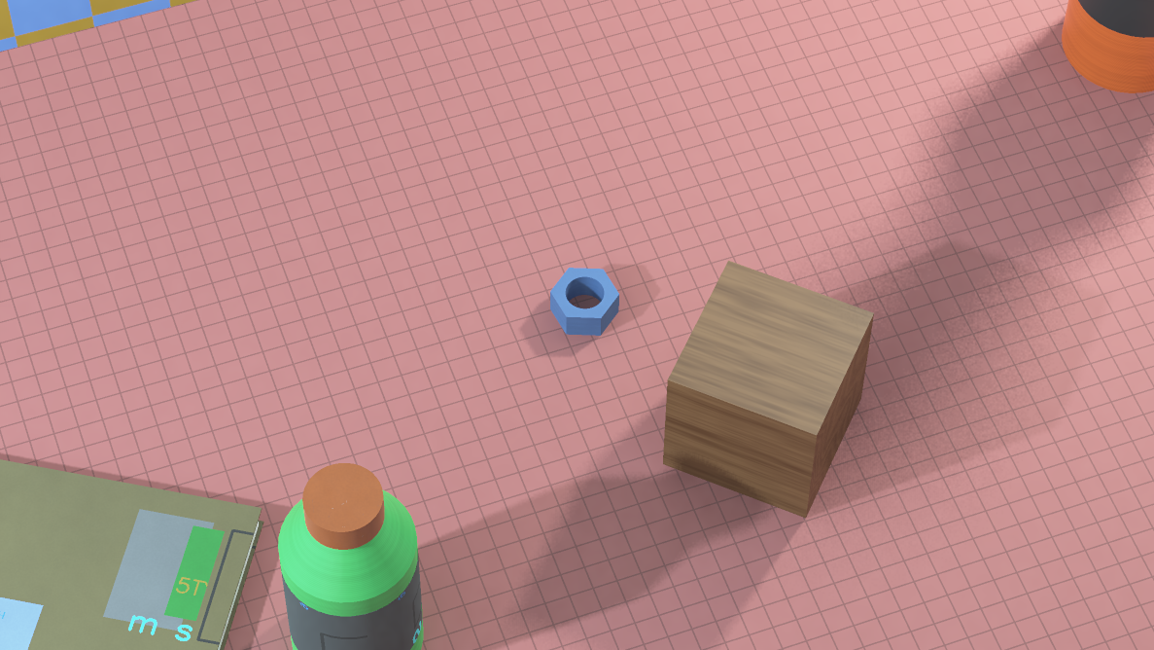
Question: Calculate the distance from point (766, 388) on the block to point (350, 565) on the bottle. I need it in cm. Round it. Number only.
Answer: 19

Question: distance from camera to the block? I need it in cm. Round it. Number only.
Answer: 124

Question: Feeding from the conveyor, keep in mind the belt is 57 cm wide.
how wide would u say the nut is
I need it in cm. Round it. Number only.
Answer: 3

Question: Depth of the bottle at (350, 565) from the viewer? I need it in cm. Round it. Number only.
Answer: 116

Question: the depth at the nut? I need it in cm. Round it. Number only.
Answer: 134

